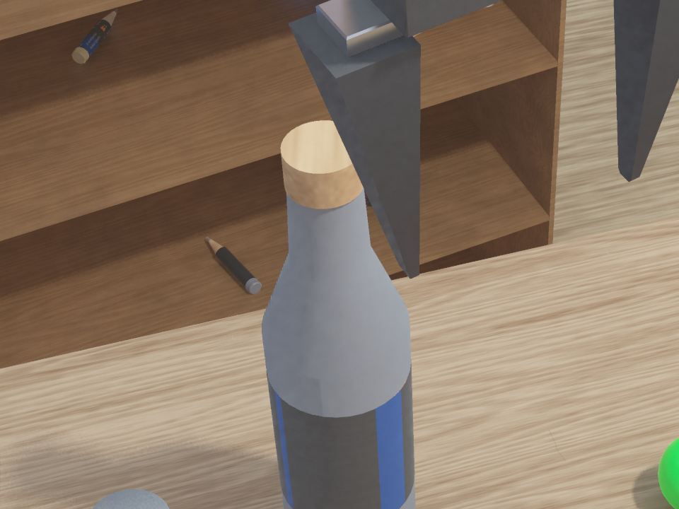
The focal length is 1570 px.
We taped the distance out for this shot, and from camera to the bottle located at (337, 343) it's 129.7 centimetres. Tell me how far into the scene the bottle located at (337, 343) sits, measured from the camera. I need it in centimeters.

Depth: 129.7 centimetres.

